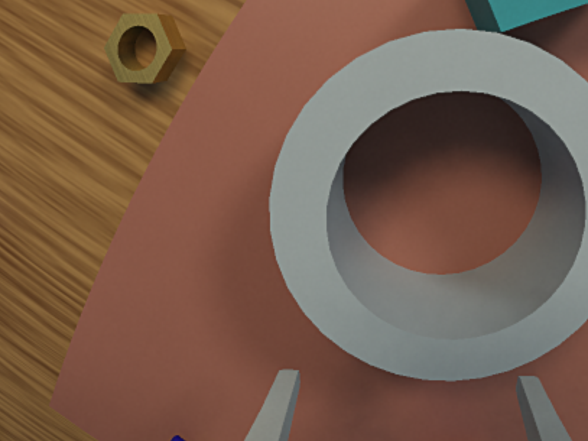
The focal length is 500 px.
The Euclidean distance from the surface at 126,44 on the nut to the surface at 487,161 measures 5.7 inches.
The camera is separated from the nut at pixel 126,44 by 7 inches.
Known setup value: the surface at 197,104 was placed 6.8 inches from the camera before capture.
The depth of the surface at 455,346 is 5.3 inches.
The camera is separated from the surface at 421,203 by 6.6 inches.
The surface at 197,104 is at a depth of 6.8 inches.
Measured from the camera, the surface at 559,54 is 5.6 inches away.
